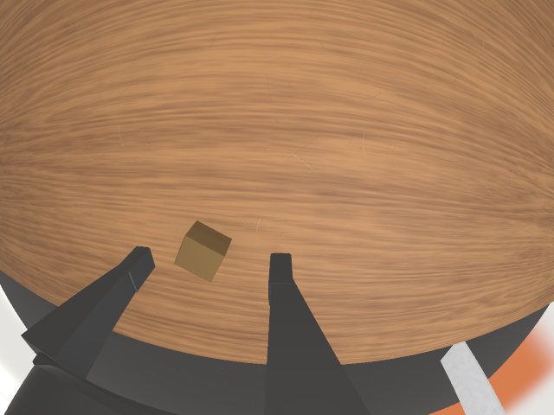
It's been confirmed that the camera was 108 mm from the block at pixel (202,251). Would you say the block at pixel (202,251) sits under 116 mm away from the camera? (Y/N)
Y

